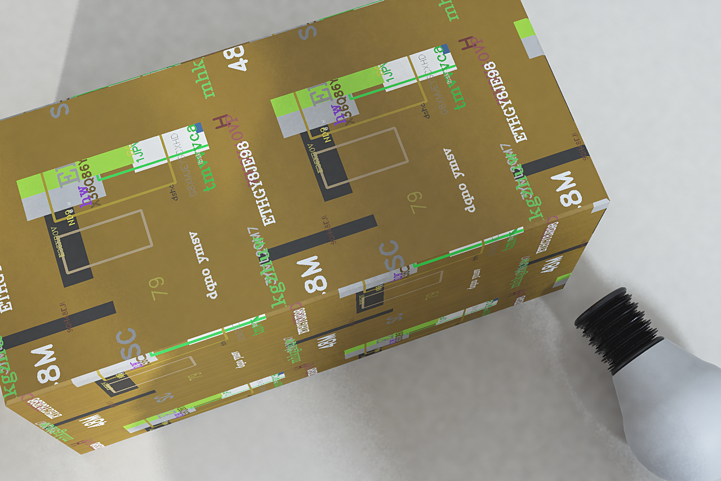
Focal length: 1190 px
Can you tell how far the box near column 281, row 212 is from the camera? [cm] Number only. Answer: 26
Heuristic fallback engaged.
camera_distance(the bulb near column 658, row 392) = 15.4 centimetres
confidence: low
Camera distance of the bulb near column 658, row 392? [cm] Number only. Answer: 28.9
